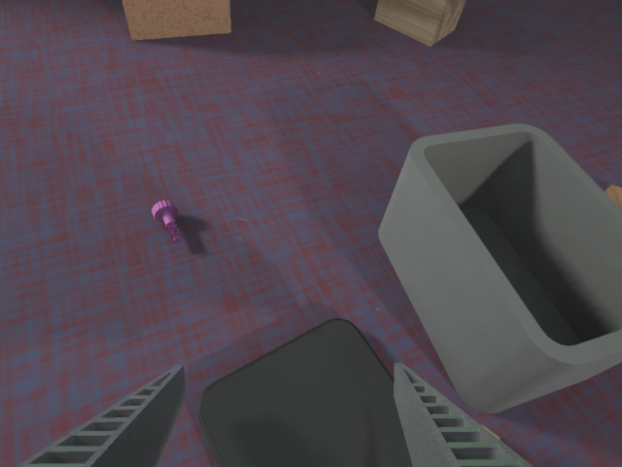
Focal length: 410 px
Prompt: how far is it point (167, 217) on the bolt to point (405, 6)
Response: They're about 11 inches apart.

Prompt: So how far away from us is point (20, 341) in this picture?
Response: It's roughly 7 inches from the lens.

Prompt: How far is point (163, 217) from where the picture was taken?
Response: Close to 8 inches.

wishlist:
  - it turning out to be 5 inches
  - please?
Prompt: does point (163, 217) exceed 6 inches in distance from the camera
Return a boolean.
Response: True

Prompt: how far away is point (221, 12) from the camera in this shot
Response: It's 12 inches away.

